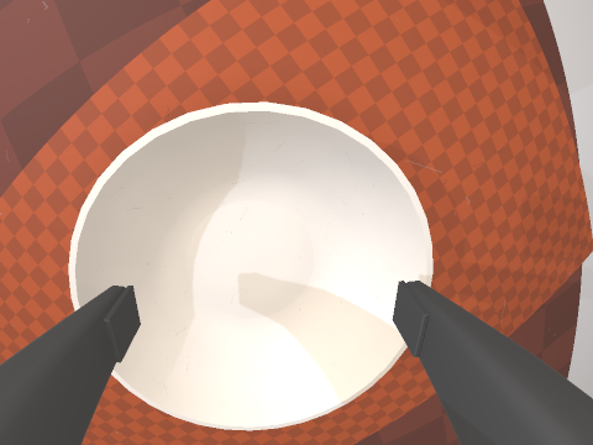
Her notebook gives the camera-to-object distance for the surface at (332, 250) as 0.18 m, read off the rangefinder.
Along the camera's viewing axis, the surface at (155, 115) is 0.15 m out.
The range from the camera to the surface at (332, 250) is 0.18 m.
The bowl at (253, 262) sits 0.176 m from the camera.
